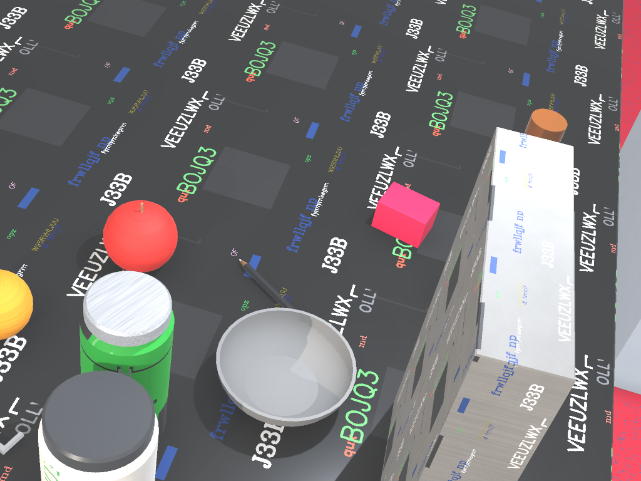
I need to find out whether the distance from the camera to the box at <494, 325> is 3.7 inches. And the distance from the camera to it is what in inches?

approximately 19.1 inches

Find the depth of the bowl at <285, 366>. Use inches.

approximately 32.6 inches

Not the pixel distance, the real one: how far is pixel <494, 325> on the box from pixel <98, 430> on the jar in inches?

approximately 10.8 inches

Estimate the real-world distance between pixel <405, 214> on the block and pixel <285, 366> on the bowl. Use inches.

approximately 8.6 inches

